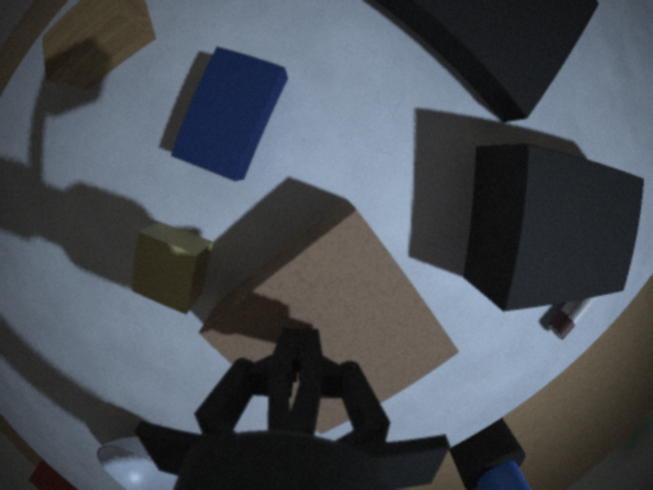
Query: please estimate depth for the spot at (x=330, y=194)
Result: About 16.5 cm
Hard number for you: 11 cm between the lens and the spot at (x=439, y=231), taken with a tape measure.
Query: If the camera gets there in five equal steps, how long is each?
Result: 2.2 cm
